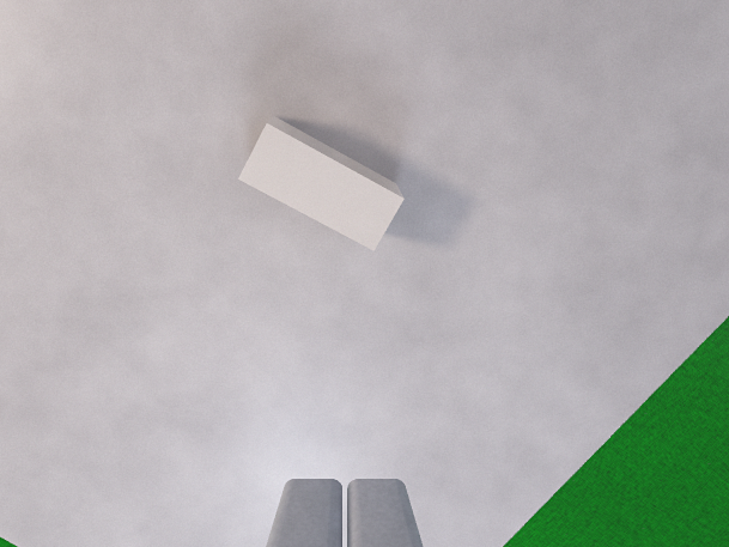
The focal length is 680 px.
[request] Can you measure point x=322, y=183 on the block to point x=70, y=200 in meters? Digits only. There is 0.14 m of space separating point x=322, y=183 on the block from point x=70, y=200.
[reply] 0.14
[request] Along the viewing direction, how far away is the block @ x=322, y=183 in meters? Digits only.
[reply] 0.315
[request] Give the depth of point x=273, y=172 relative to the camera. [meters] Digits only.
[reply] 0.312
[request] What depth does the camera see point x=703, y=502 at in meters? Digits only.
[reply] 1.198
